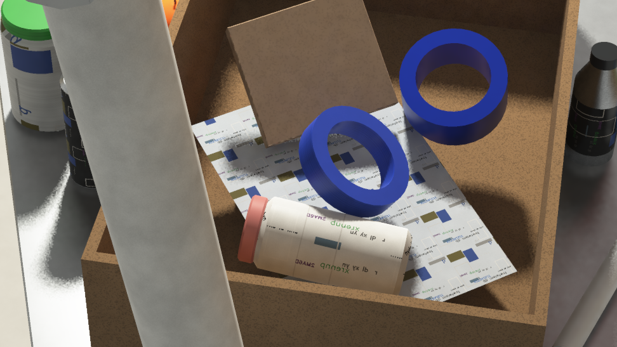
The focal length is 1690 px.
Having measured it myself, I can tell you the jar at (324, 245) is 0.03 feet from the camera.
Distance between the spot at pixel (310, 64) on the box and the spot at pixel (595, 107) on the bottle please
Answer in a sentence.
I'd say 1 foot.
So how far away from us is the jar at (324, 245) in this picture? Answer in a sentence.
About 5.1 feet, going by the photo. Is 0.03 feet a typo?
